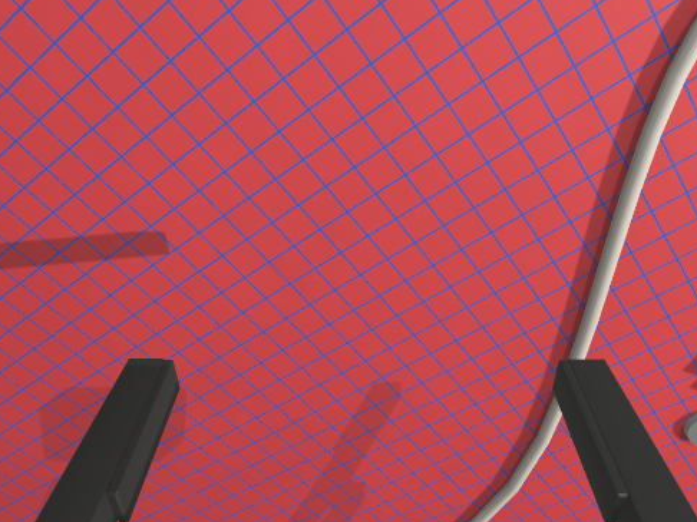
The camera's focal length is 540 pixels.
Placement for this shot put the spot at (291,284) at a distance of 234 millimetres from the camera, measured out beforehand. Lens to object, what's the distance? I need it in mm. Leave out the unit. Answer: 234
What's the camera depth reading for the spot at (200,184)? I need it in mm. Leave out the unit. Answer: 209
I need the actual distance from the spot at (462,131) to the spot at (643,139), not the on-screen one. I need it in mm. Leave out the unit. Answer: 63
